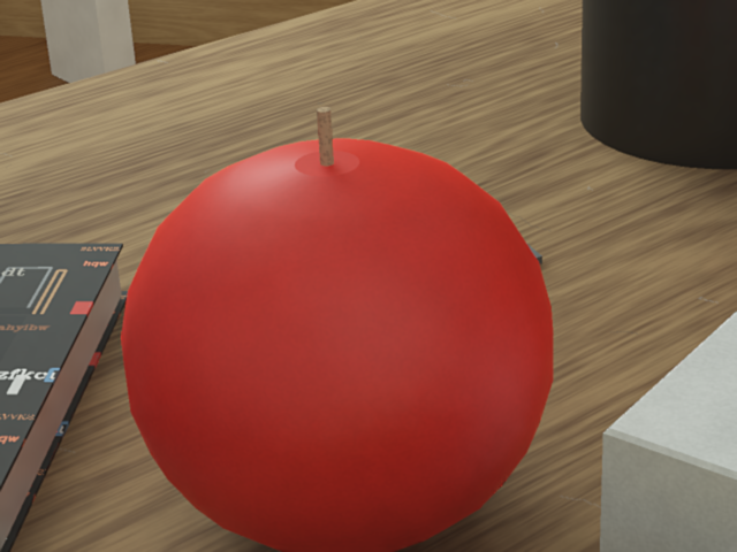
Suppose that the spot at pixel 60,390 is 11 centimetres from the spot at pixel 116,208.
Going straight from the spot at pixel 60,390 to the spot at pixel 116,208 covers 11 centimetres.
